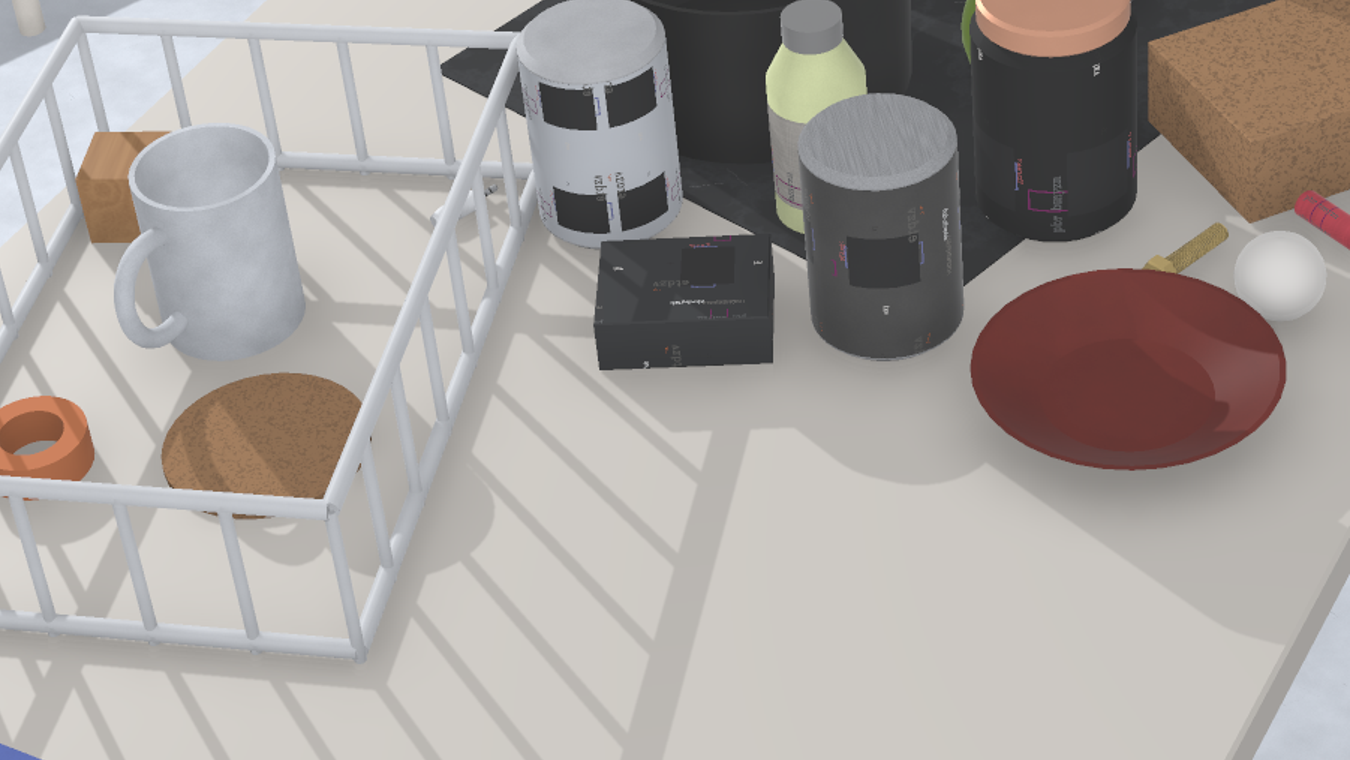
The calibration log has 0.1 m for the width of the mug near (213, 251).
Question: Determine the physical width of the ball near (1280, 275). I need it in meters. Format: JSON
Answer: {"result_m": 0.05}

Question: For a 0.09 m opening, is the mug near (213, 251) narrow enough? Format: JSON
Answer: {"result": false}

